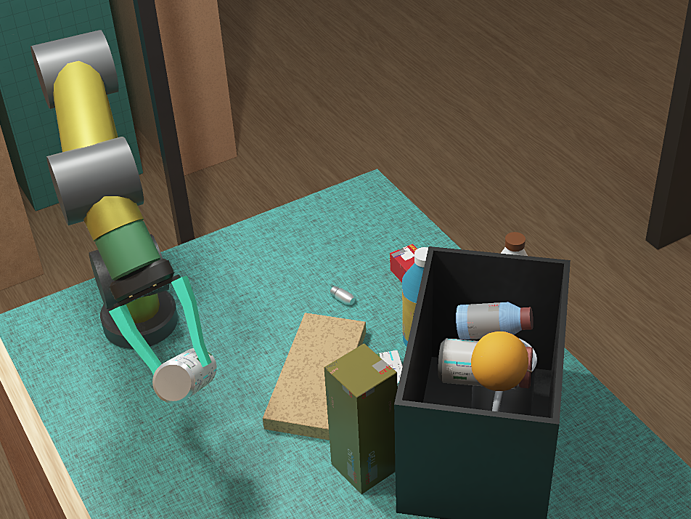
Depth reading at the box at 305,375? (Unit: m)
1.65m

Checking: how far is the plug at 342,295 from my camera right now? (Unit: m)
1.79m

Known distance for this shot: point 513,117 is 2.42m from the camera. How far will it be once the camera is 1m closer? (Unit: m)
1.42m

